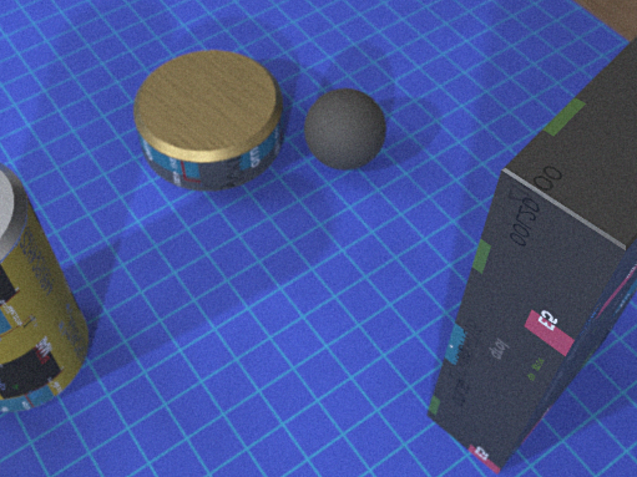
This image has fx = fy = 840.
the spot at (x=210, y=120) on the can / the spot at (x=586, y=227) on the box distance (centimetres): 26.7
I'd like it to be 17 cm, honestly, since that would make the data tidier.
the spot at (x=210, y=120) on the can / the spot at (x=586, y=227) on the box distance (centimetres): 26.7
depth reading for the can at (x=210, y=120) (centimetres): 45.6
